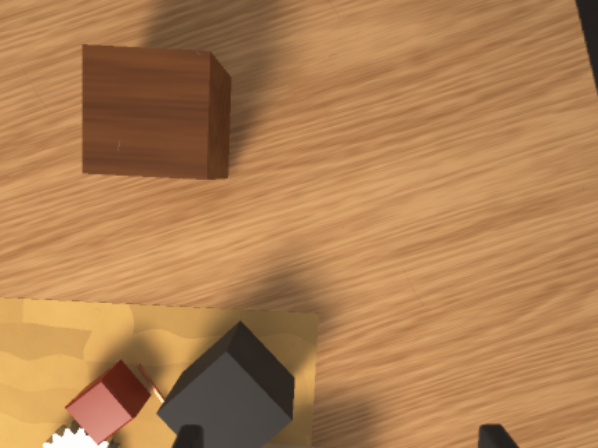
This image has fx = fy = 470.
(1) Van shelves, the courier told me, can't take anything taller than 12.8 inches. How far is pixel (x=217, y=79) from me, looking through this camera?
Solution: 8.6 inches.
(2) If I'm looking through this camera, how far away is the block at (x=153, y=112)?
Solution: The block at (x=153, y=112) sits about 8.1 inches away.
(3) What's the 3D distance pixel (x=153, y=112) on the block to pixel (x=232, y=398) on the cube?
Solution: Approximately 5.4 inches.
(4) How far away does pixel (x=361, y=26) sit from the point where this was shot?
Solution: It's about 9.9 inches away.
